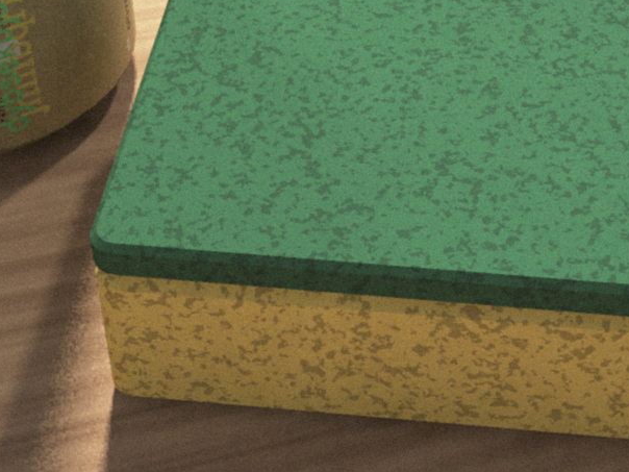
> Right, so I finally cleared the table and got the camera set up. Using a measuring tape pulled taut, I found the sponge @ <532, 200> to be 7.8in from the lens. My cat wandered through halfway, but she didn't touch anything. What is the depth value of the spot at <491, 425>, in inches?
8.2
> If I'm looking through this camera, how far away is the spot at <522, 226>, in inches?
7.7
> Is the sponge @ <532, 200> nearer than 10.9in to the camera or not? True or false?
true
